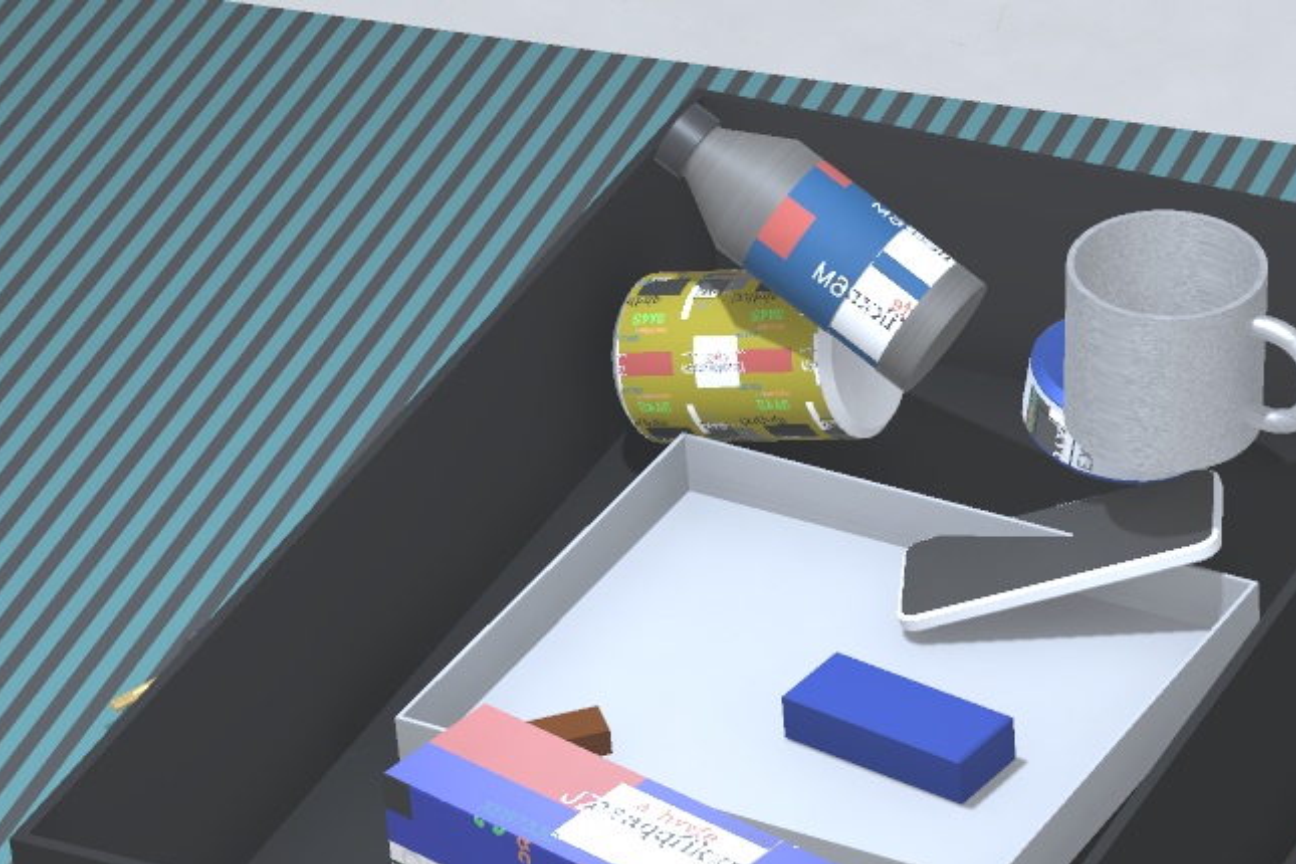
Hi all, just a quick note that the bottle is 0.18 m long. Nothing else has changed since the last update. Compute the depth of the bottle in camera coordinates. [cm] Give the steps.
Real size ≈ 18.0 cm (given)
Edges: (671, 128), (951, 343)
Size in the image = √((951 - 671)² + (343 - 128)²) = 353 px
Focal length ≈ 7490 px
Distance = focal length × real size / size in the image = 7490 × 18.0 / 353 = 381.9 cm
